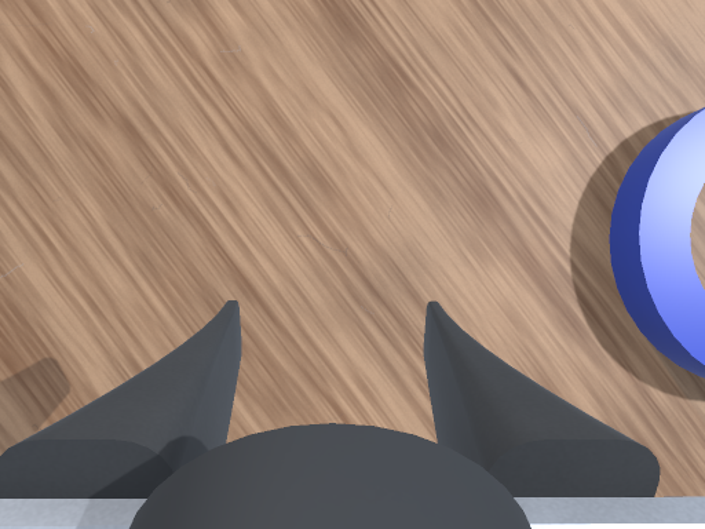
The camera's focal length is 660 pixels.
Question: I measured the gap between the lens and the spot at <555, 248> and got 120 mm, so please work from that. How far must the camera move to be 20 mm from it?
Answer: 100 mm

